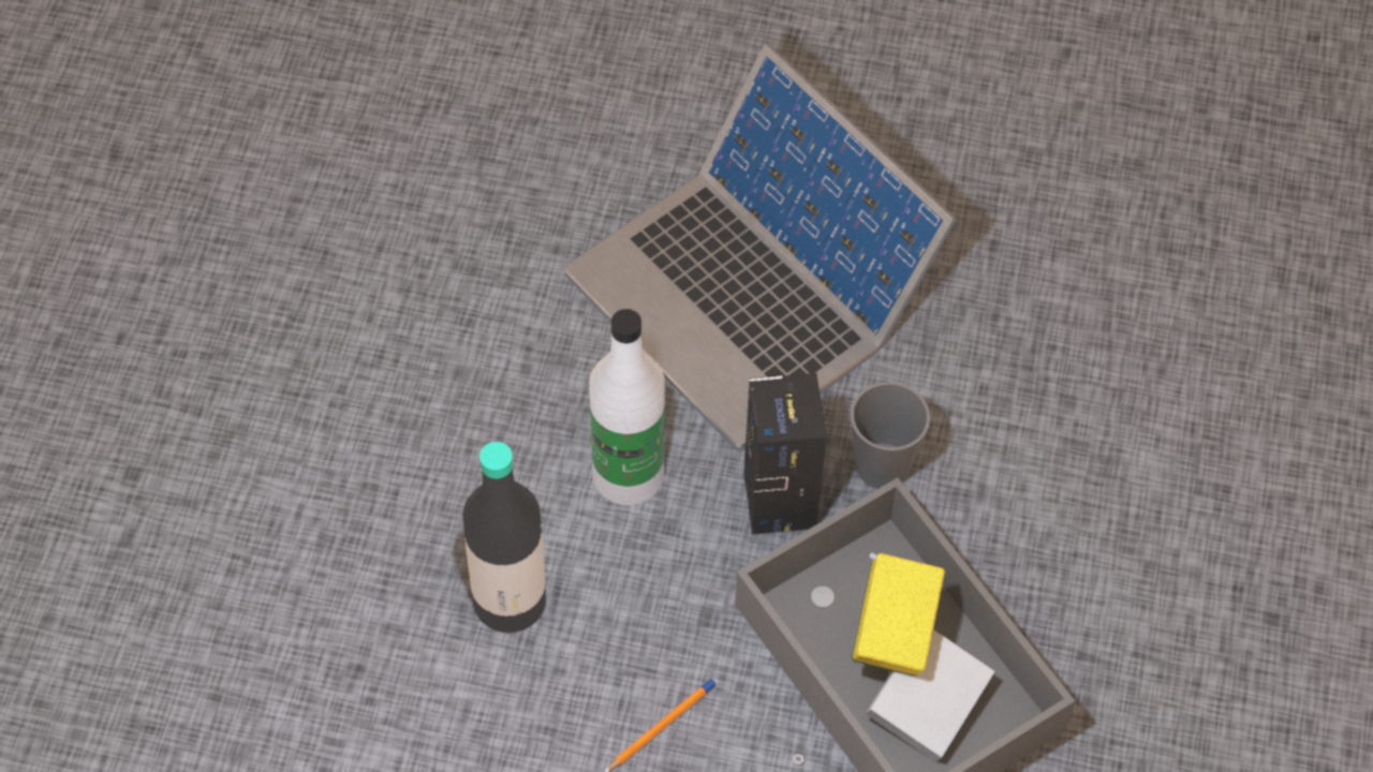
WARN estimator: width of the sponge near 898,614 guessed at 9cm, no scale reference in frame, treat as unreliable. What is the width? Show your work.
Depth ≈ 270.9 cm
Endpoints: (863, 607), (933, 622)
Apparent size = √((933 − 863)² + (622 − 607)²) = 72 px
Focal length ≈ 2740 px
Physical size = depth × apparent size / focal length = 270.9 × 72 / 2740 = 7.1 cm
